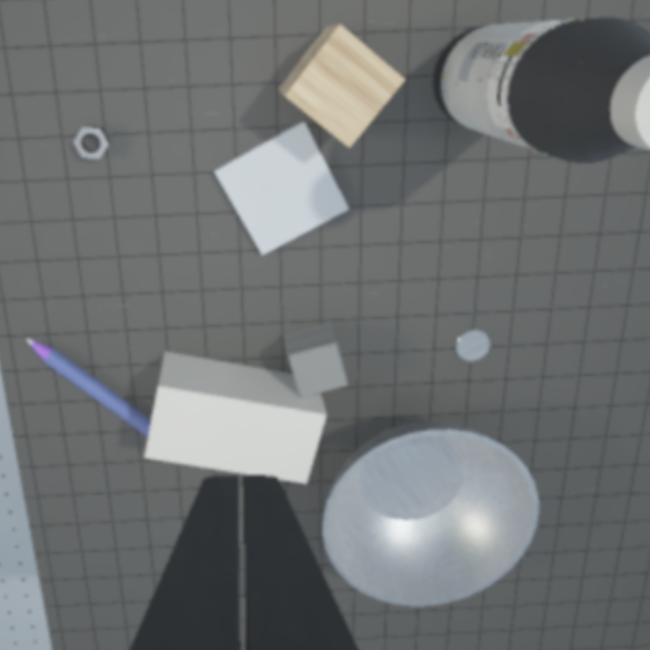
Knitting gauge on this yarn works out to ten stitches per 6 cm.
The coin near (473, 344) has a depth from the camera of 40 cm.
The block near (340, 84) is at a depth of 29 cm.
